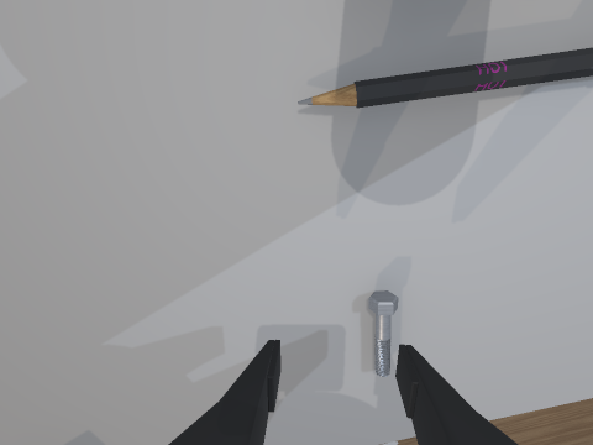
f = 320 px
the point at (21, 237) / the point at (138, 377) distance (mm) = 97
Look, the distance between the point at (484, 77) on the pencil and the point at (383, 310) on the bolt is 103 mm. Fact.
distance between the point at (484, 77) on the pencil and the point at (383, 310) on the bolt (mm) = 103
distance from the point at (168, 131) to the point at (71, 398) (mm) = 166
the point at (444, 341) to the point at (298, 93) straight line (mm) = 139
